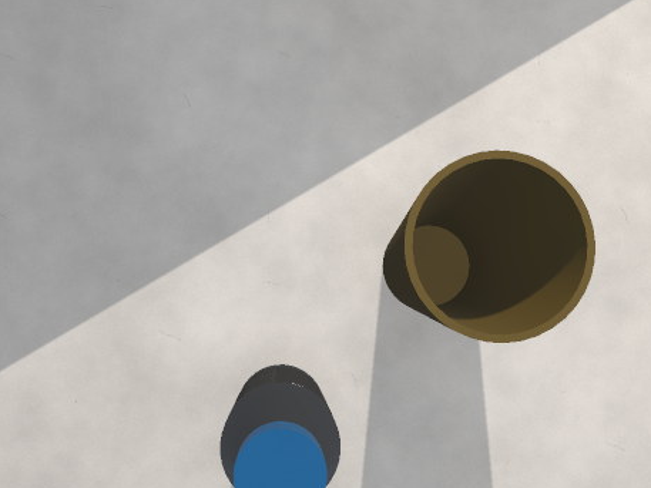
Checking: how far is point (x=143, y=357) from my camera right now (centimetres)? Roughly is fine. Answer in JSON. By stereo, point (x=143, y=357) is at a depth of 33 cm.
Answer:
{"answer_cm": 33}
